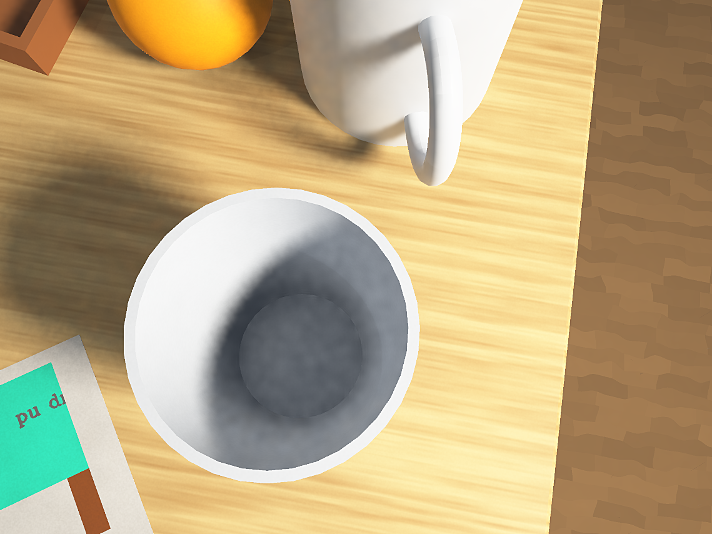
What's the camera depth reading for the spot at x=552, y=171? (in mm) 261 mm
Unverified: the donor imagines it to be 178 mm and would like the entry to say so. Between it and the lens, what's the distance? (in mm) 261 mm
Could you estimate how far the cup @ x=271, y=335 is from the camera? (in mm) 242 mm
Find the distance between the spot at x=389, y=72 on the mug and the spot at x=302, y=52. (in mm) 49 mm
